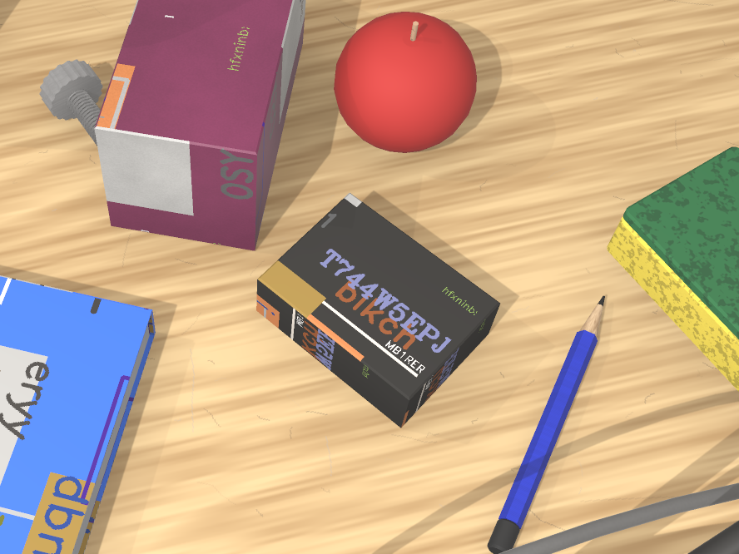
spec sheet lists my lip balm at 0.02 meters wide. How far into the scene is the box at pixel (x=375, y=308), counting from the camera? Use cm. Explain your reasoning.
True span: about 8.6 cm
Opposite edges: (297, 241), (454, 369)
Apparent span = sqrt((454 - 297)^2 + (369 - 241)^2) = 203 px
Focal length: about 1190 px
Depth = focal length * true span / apparent span = 1190 * 8.6 / 203 = 50.4 cm
